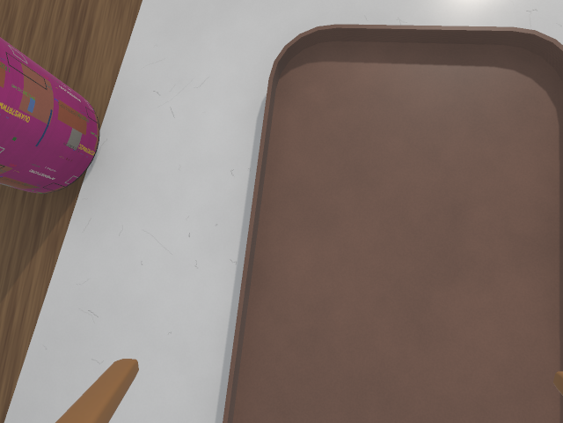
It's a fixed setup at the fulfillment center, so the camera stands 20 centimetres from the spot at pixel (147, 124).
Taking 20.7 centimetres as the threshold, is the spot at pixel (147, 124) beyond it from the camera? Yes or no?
no
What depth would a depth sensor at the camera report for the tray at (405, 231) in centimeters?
It's 16.9 centimetres away.
